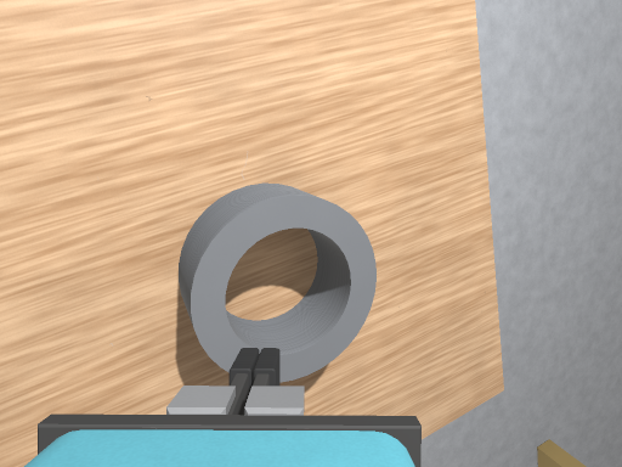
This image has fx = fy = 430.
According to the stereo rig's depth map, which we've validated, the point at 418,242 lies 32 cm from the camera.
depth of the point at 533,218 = 168 cm.
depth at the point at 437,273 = 34 cm.
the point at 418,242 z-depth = 32 cm.
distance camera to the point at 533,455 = 209 cm.
